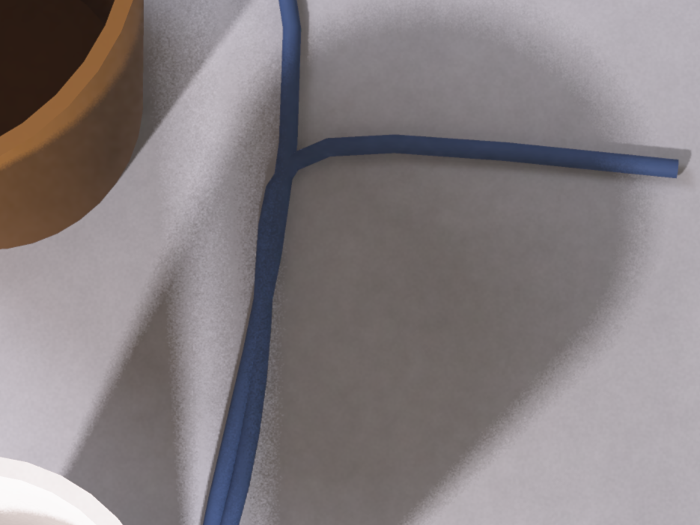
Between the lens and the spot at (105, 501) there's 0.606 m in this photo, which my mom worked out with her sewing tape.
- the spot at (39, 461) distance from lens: 0.609 m
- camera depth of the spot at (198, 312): 0.617 m
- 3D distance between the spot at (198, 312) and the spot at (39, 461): 0.058 m
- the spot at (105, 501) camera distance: 0.606 m
